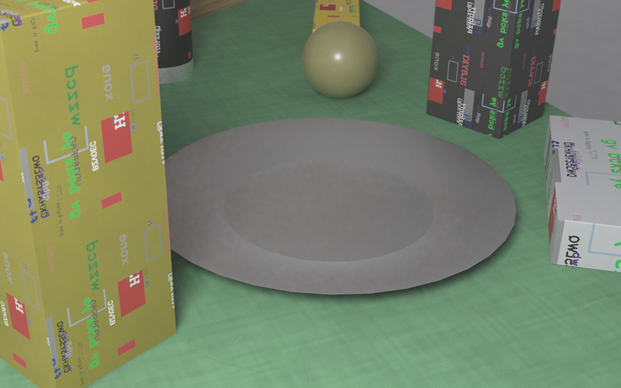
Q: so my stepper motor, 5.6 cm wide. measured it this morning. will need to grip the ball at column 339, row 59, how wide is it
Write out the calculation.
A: Distance from the camera ≈ 74.4 cm
Edges: (302, 59), (377, 59)
Size in the image = 377 − 302 = 75 px
Focal length ≈ 870 px
Actual size = distance from the camera × size in the image / focal length = 74.4 × 75 / 870 = 6.4 cm
